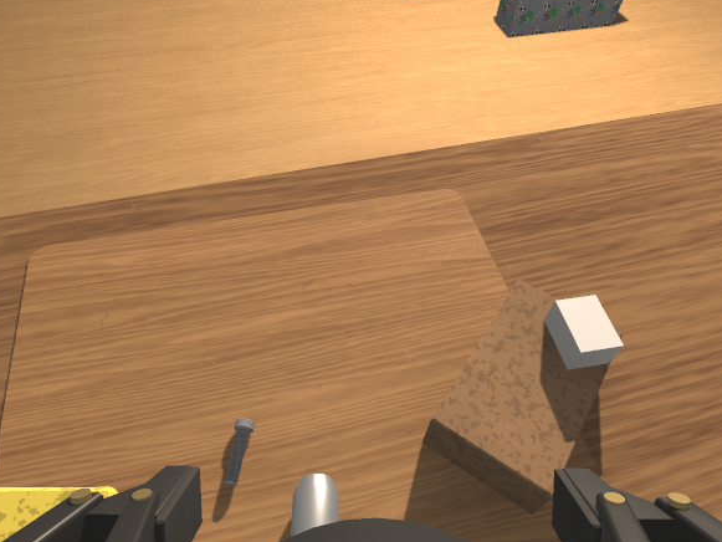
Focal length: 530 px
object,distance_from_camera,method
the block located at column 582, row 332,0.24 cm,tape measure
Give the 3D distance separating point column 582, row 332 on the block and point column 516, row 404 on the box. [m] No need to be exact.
0.05 m
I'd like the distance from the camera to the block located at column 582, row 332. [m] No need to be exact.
That 0.24 cm doesn't fit this picture. I'd estimate 0.24 m.
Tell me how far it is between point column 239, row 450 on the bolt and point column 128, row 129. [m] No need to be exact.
1.31 m
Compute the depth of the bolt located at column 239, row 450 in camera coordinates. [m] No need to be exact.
0.24 m
